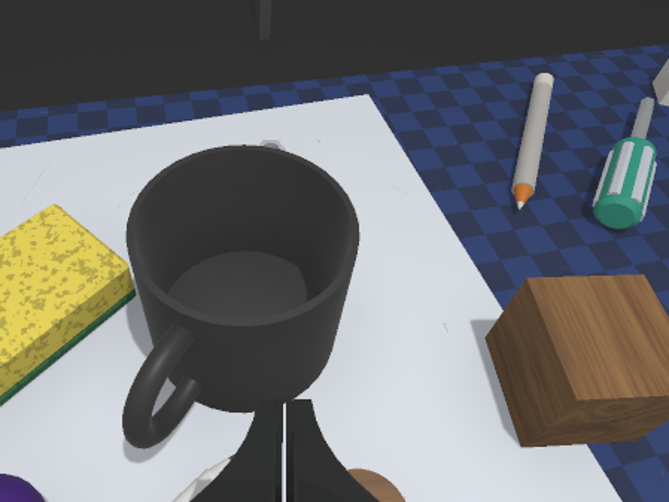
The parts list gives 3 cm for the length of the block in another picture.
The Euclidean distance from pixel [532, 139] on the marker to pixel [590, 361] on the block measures 19 cm.
